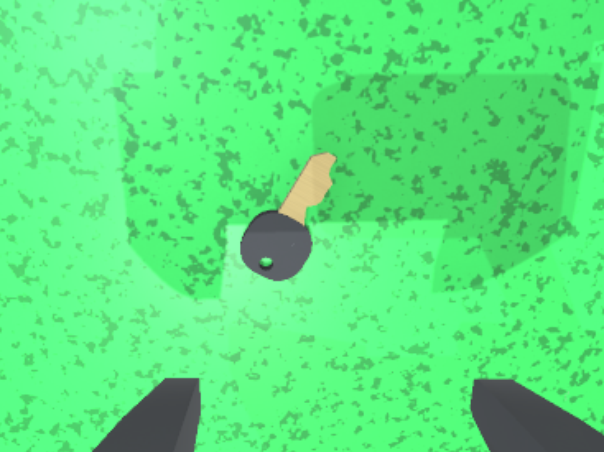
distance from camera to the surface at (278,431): 14 cm
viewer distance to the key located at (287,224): 12 cm
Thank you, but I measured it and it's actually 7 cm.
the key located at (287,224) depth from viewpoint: 7 cm
